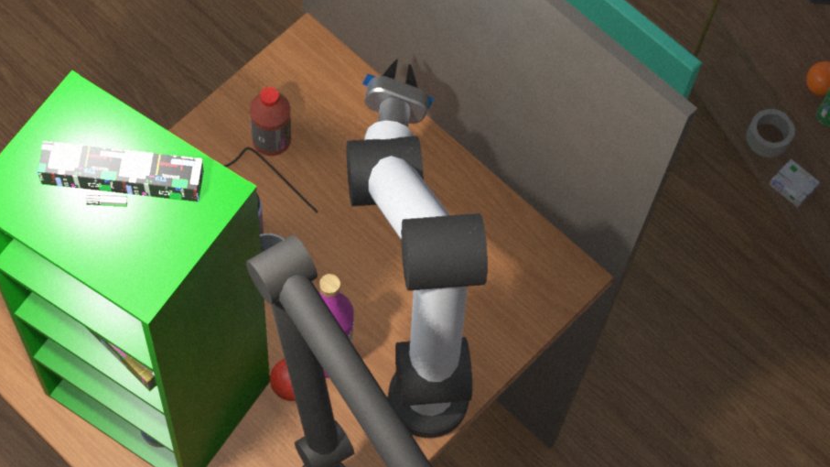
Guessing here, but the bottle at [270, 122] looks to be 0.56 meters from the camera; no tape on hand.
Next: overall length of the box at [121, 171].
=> 0.2 meters
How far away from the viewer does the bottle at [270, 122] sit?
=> 2.8 meters
